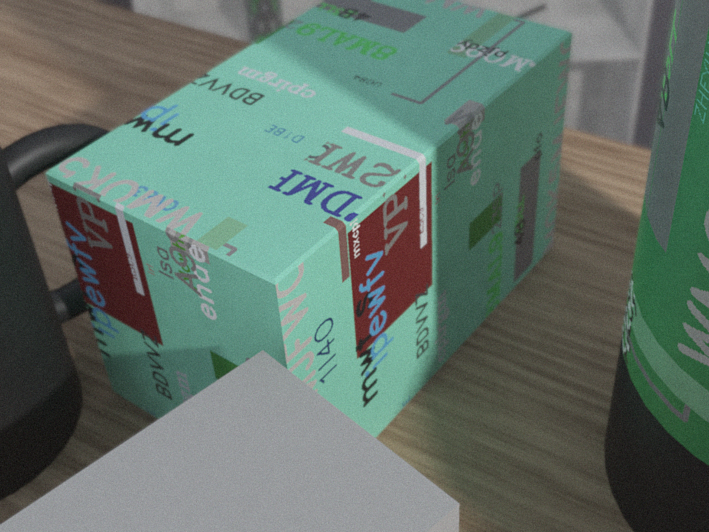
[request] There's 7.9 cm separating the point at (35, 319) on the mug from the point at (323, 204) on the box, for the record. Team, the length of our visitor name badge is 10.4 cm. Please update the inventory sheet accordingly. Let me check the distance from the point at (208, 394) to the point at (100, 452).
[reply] 7.7 cm
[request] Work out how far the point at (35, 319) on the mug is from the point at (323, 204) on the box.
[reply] 7.9 cm
